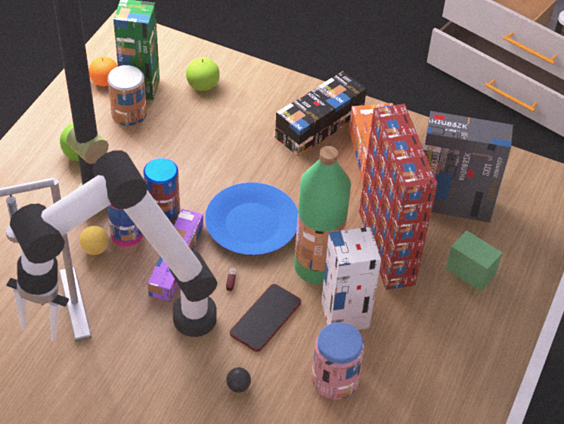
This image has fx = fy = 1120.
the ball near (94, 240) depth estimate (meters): 2.08
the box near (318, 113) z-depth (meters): 2.28
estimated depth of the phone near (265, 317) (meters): 2.03
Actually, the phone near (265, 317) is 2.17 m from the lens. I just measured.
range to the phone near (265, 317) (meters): 2.17
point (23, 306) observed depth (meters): 1.9
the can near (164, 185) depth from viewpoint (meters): 2.23
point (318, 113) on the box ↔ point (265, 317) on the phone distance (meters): 0.51
